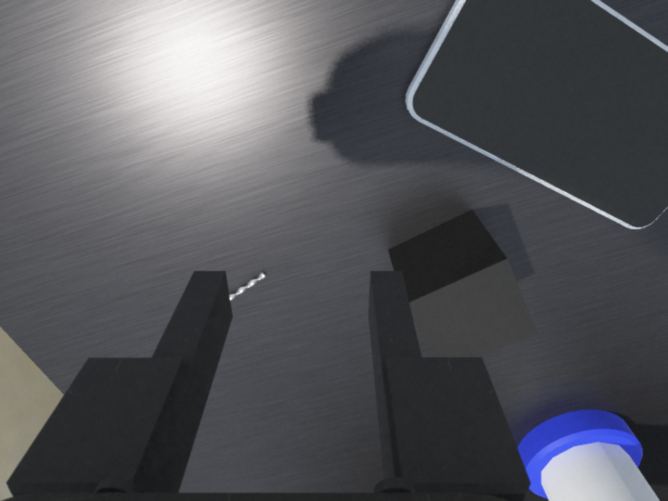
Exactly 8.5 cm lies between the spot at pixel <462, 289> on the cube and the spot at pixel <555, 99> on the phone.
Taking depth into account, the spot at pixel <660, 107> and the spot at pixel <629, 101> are 1.4 cm apart.
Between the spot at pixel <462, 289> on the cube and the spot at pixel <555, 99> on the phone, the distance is 8.5 cm.
